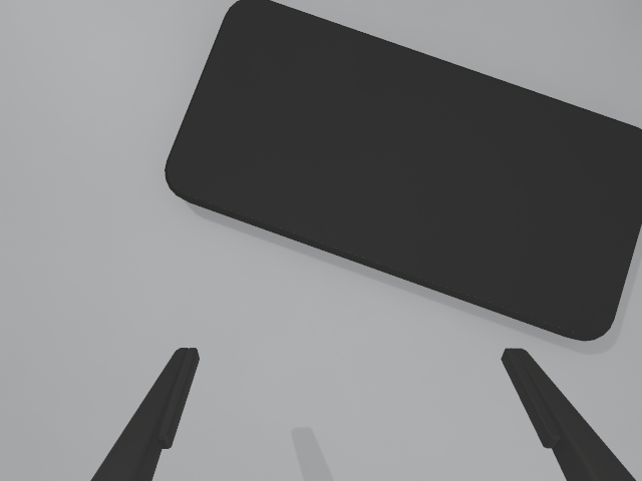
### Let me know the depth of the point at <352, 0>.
The z-distance from the camera to the point at <352, 0> is 14.2 cm.

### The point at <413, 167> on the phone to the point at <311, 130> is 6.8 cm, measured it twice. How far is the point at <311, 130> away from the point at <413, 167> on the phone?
Measured in 3D, the distance from the point at <413, 167> on the phone to the point at <311, 130> is 6.8 cm.

